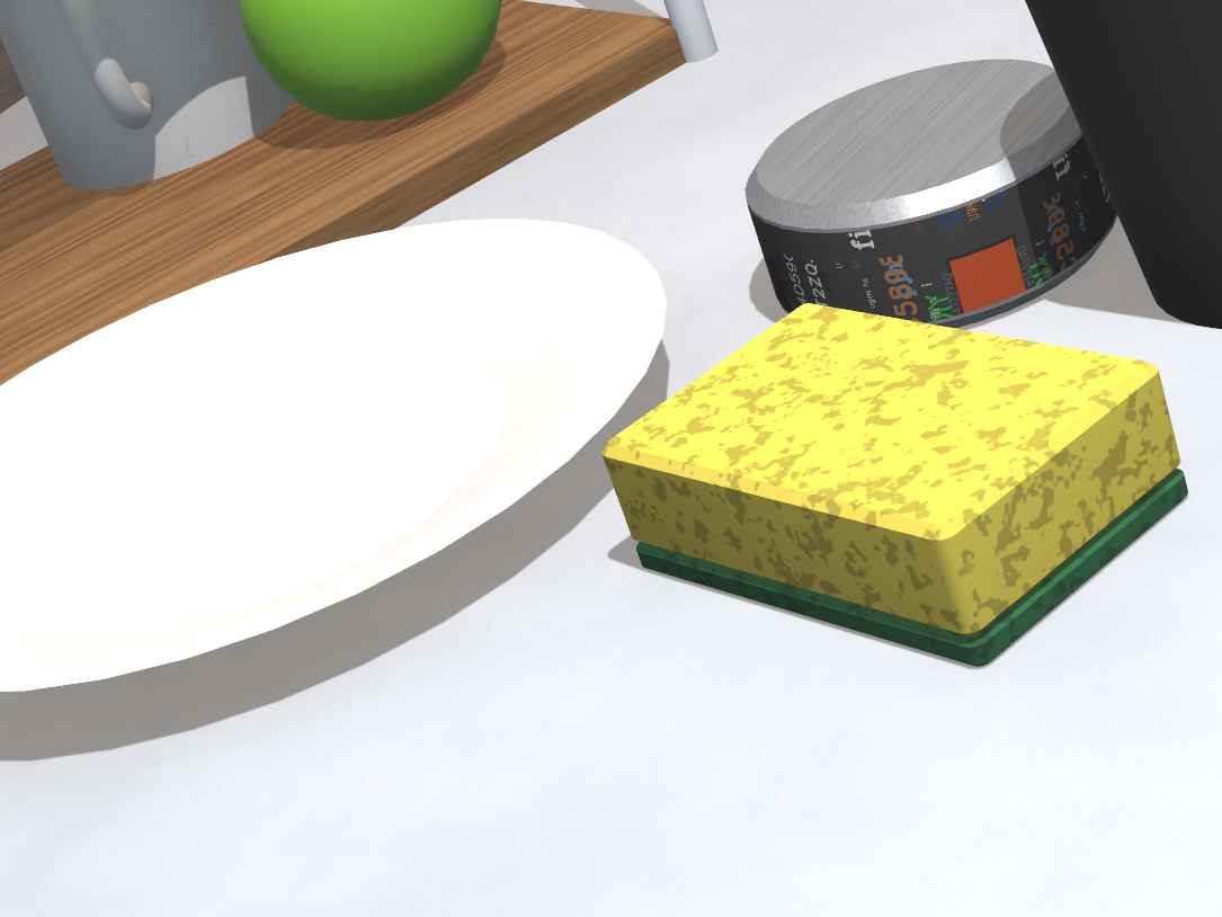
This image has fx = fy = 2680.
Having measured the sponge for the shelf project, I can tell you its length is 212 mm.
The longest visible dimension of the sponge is 212 mm.
